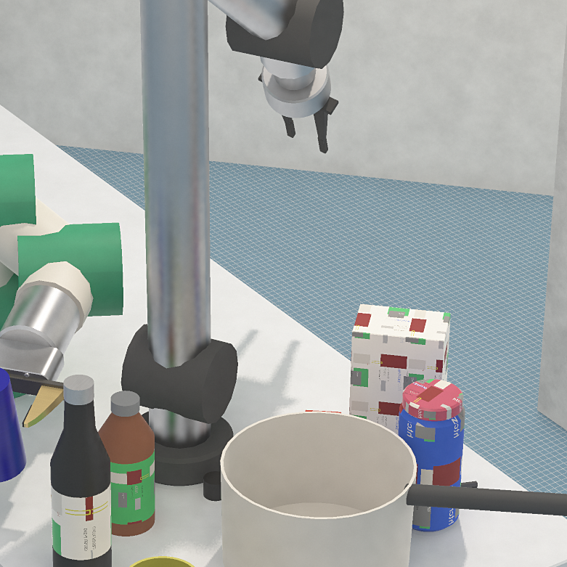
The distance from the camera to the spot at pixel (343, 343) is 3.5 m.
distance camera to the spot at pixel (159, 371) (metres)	2.18
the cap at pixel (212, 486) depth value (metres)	2.18
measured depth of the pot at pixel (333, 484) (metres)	2.18
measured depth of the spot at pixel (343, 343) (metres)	3.5
